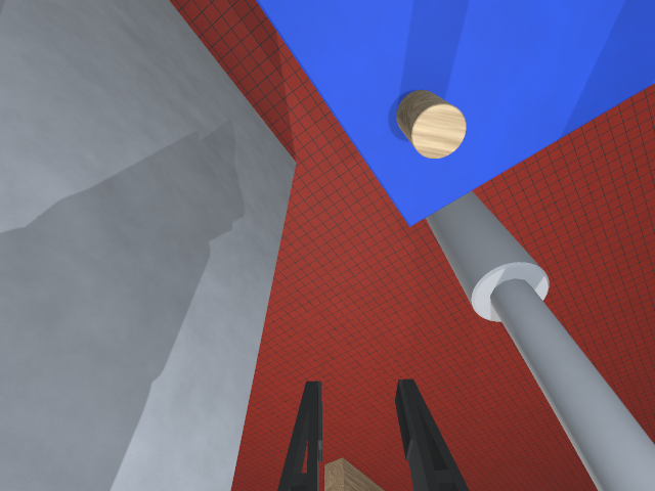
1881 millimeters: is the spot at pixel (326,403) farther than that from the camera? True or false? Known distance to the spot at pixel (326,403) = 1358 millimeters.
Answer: False.
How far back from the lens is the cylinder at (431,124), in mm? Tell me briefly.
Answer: 240 millimeters from the camera.
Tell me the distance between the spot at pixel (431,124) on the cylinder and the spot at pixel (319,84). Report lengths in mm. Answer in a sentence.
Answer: I get 97 millimeters.
